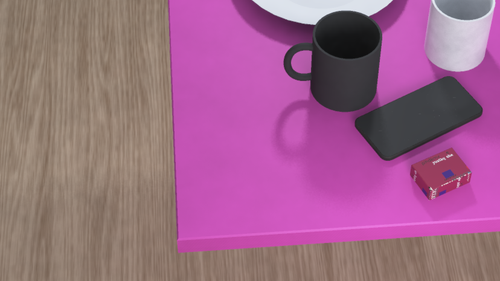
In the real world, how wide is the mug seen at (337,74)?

0.12 meters.

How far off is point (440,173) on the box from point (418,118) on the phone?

0.1 meters.

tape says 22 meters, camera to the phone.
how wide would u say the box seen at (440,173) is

0.06 meters.

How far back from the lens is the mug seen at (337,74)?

1.53 meters.

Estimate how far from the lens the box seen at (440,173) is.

1.49 meters.

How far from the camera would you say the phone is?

I think there's been a mix-up: it looks like 1.56 meters, not 22 meters.

